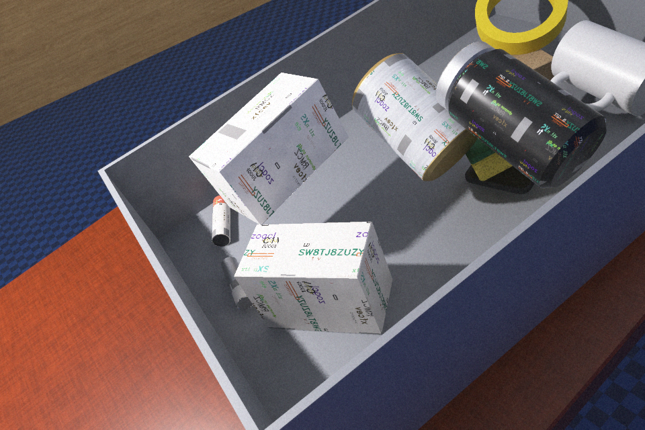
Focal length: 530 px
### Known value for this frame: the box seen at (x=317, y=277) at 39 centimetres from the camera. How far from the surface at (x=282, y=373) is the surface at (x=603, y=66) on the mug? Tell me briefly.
Straight line: 40.2 centimetres.

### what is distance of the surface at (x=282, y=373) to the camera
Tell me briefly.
The camera is 43.1 centimetres from the surface at (x=282, y=373).

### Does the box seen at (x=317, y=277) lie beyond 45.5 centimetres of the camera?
no

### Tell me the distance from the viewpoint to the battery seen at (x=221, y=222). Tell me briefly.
Depth: 56.3 centimetres.

